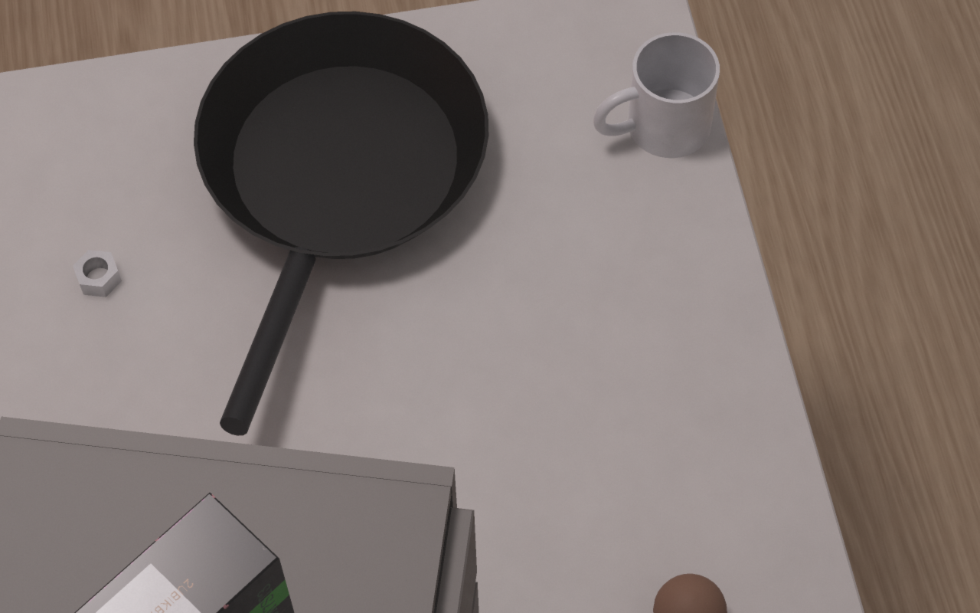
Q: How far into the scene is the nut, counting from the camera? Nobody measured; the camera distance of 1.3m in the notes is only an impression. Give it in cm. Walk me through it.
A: Actual size ~ 3.2 cm
Endpoints: (78, 280), (116, 266)
Size in the image = sqrt((116 - 78)**2 + (280 - 266)**2) = 40 px
Focal length ~ 1980 px
Depth = focal length * actual size / size in the image = 1980 * 3.2 / 40 = 158.4 cm
